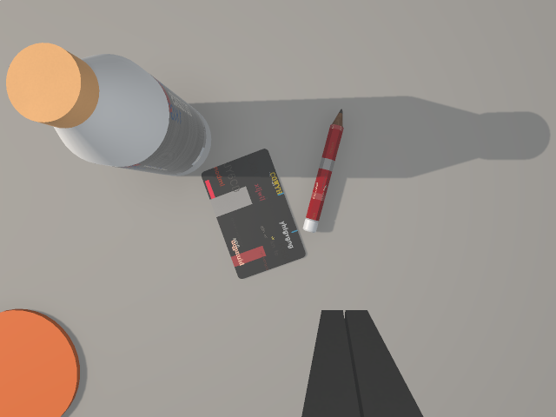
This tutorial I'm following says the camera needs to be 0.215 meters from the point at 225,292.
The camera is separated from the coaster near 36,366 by 0.308 meters.
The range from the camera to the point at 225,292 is 0.298 meters.
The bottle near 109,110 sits 0.17 meters from the camera.
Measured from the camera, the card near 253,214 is 0.294 meters away.
